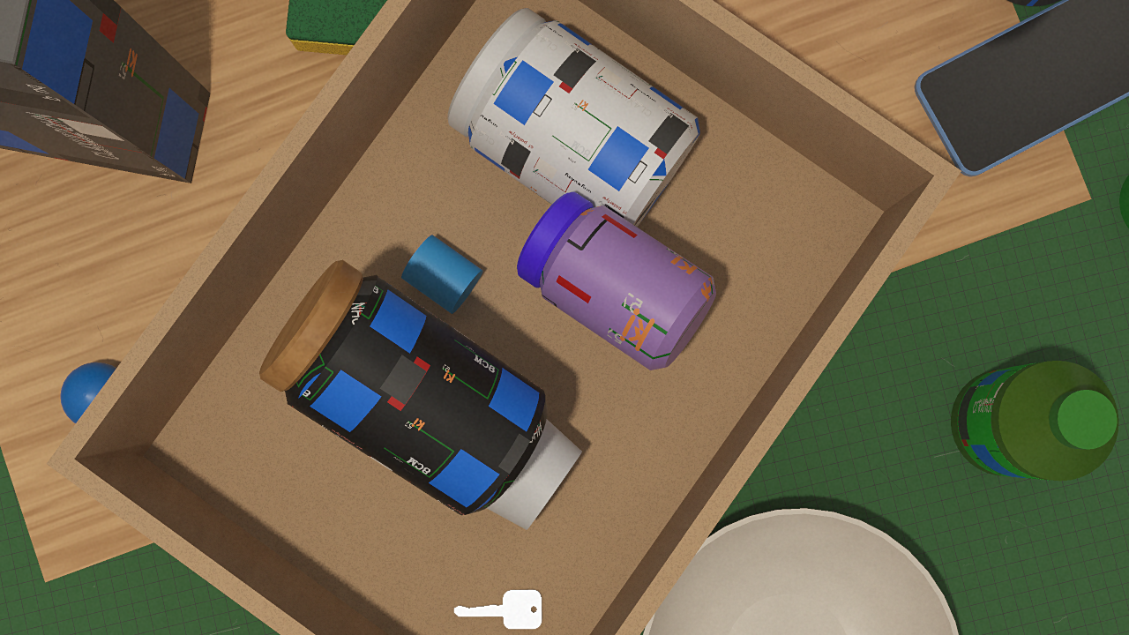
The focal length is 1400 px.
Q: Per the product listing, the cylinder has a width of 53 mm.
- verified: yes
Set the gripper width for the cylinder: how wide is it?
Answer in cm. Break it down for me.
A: Real size ≈ 5.3 cm (as stated)
No estimate is needed, so the answer is 5.3 cm.
